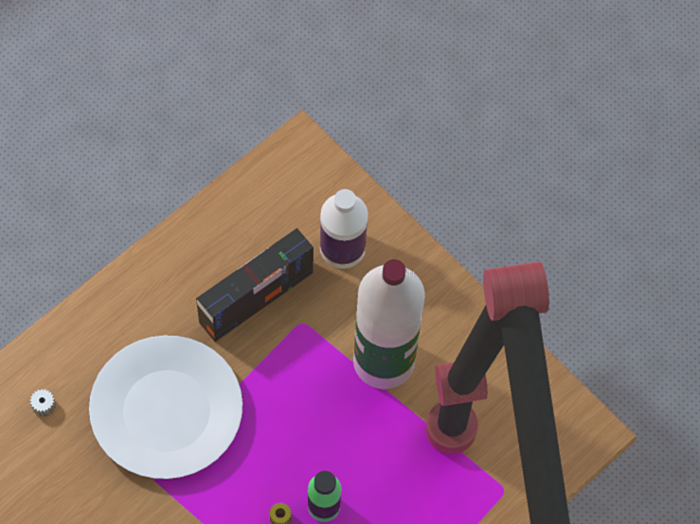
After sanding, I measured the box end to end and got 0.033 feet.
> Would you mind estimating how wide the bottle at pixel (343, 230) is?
0.2 feet
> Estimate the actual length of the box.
Roughly 0.6 feet. The 0.033 feet figure must have the wrong number or unit.
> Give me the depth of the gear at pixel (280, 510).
9 feet
